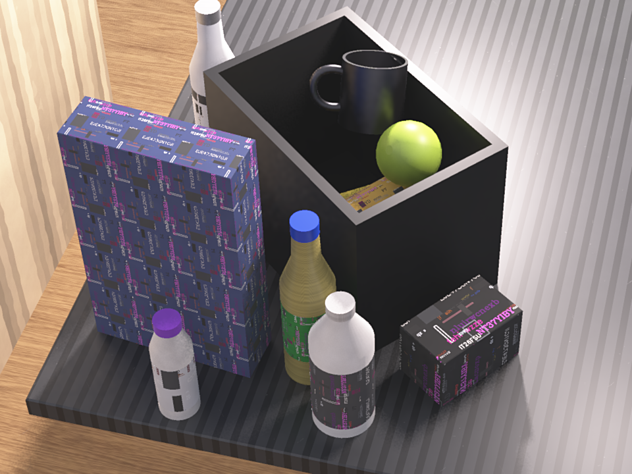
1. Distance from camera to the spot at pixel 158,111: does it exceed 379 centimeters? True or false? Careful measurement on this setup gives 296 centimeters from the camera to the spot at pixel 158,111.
False.
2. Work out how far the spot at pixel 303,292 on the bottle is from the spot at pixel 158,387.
19 centimeters.
